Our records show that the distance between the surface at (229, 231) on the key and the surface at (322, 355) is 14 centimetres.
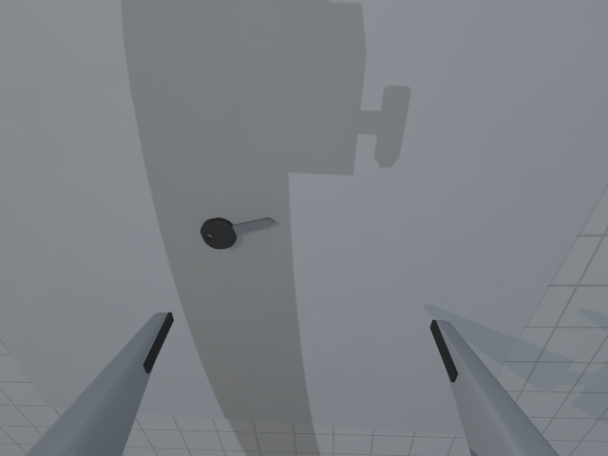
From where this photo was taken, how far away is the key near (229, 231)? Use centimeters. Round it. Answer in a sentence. The camera is separated from the key near (229, 231) by 21 centimetres.
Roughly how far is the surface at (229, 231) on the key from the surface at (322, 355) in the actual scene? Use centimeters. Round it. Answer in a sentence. Taking depth into account, the surface at (229, 231) on the key and the surface at (322, 355) are 14 centimetres apart.
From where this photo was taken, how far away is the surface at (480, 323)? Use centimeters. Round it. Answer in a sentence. Measured from the camera, the surface at (480, 323) is 25 centimetres away.
